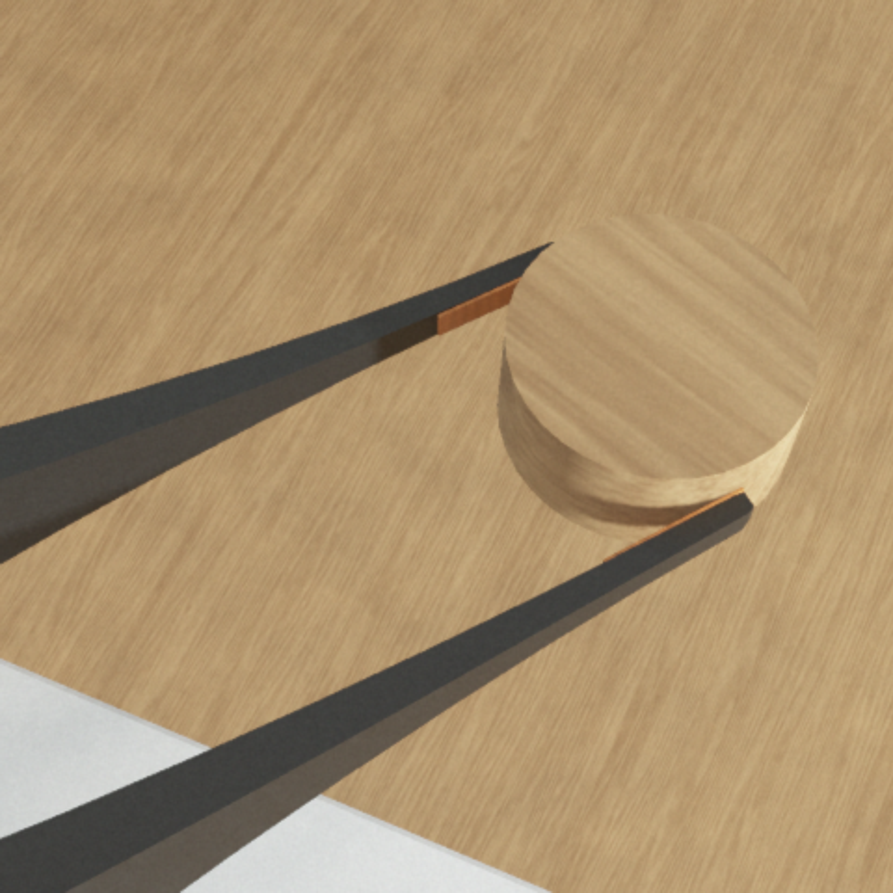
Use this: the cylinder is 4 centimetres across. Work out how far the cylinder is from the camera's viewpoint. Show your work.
True size: about 4.0 cm (your figure)
Opposite edges: (501, 362), (810, 394)
Size in the image = sqrt((810 - 501)^2 + (394 - 362)^2) = 311 px
Focal length: about 1840 px
Distance from the camera = focal length * true size / size in the image = 1840 * 4.0 / 311 = 23.7 cm
